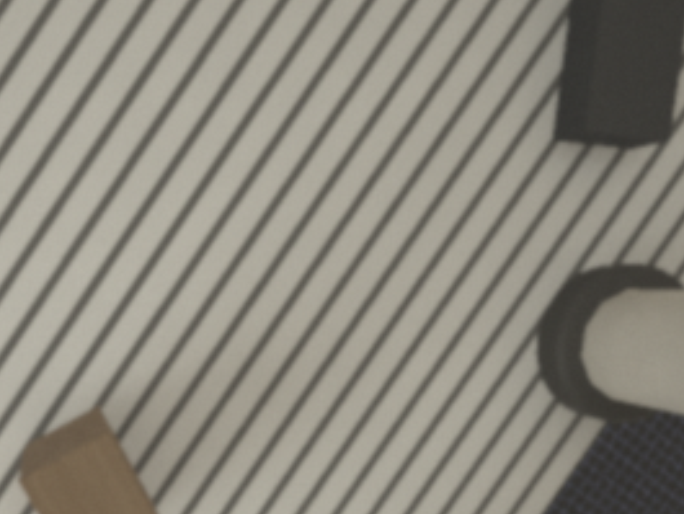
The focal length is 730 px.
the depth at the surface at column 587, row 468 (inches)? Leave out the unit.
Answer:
48.3
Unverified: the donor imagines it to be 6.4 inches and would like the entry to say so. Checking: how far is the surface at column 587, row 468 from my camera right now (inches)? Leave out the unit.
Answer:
48.3
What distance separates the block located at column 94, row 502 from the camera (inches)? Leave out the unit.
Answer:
11.4
